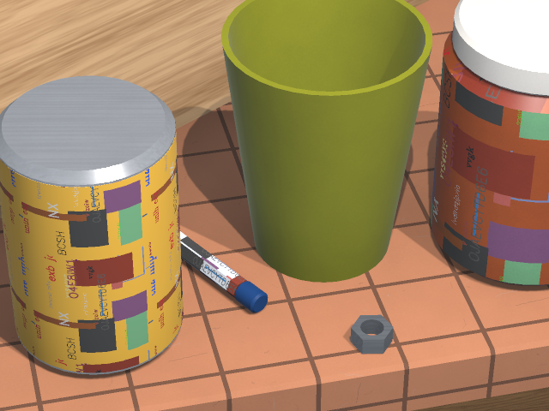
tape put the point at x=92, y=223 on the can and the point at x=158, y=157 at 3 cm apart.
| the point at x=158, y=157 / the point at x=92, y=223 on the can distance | 3 cm |
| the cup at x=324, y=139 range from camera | 58 cm |
